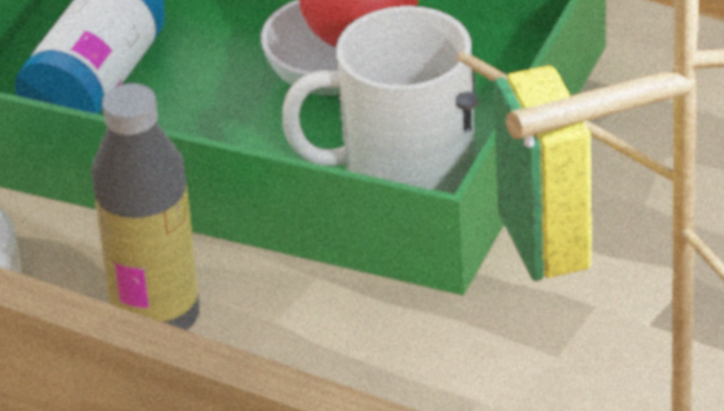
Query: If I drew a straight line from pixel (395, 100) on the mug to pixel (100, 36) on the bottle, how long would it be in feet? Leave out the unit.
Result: 0.8
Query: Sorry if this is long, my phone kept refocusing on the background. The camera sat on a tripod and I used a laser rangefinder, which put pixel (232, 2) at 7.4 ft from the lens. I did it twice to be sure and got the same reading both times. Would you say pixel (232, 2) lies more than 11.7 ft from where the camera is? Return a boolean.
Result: false
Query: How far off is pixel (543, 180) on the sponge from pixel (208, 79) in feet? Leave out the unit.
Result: 2.1
